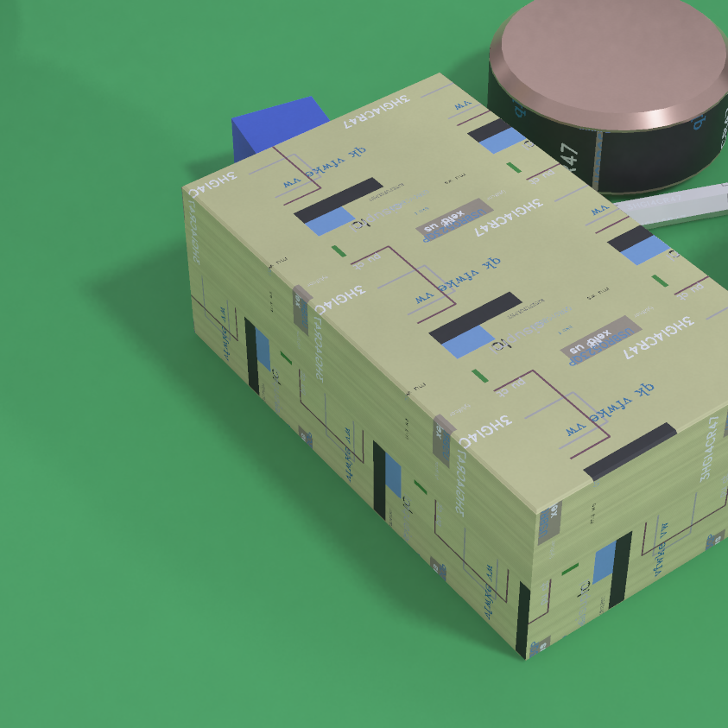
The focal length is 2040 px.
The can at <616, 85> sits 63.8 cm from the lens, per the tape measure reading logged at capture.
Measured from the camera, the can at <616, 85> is 63.8 cm away.
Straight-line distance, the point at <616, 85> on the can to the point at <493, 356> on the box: 15.7 cm.
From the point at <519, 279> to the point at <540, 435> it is 5.8 cm.
